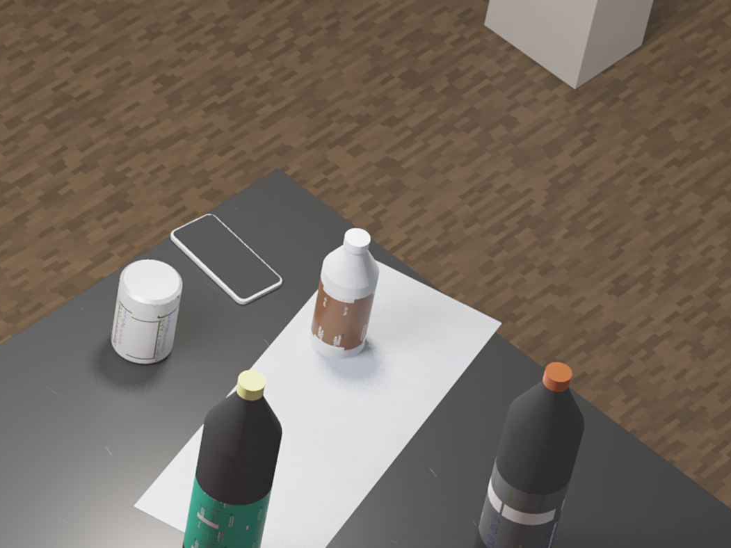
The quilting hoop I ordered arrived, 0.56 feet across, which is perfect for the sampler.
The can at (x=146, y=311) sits 15.1 feet from the camera.
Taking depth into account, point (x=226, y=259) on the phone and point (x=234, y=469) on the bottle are 1.9 feet apart.
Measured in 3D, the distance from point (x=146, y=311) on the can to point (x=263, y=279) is 0.8 feet.
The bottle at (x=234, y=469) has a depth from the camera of 14 feet.
